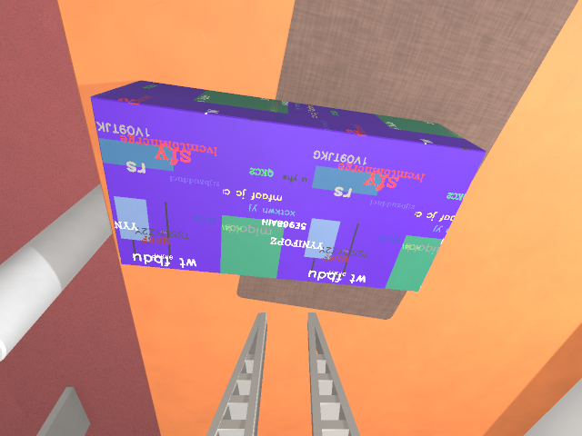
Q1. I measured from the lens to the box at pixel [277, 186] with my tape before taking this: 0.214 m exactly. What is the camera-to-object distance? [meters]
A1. 0.214

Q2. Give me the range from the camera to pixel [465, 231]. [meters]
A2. 0.33

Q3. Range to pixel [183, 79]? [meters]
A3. 0.247

